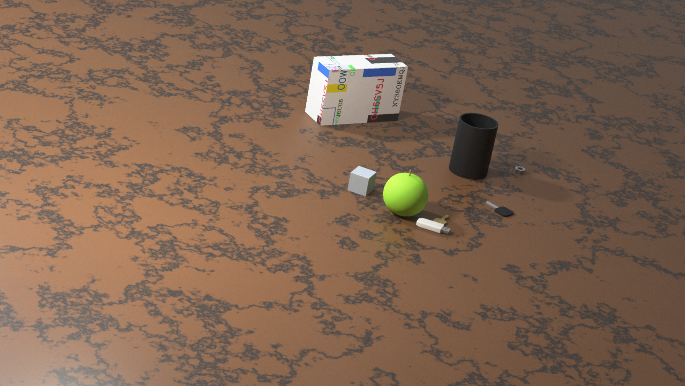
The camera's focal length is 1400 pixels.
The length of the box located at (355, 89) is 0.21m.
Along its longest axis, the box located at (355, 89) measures 0.21m.
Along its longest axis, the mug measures 0.14m.
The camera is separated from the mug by 2.84m.
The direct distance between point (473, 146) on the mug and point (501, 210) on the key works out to 0.16m.
